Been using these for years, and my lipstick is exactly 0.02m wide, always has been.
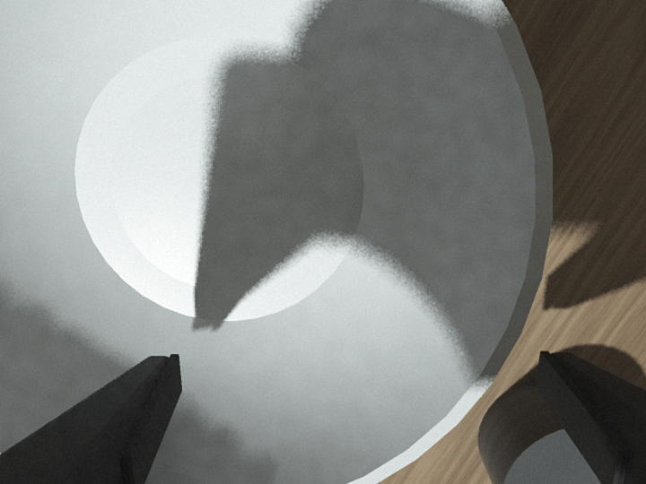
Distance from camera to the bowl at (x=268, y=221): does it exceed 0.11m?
Yes
